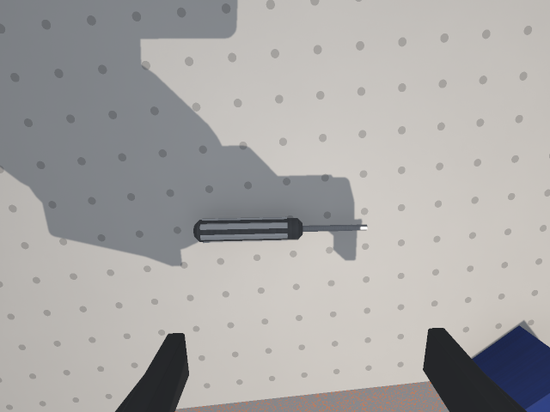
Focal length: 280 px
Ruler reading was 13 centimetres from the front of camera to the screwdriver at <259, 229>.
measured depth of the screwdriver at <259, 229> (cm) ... 13
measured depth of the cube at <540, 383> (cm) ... 13
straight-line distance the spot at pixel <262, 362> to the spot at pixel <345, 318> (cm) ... 5
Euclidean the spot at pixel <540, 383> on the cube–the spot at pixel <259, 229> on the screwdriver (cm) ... 15
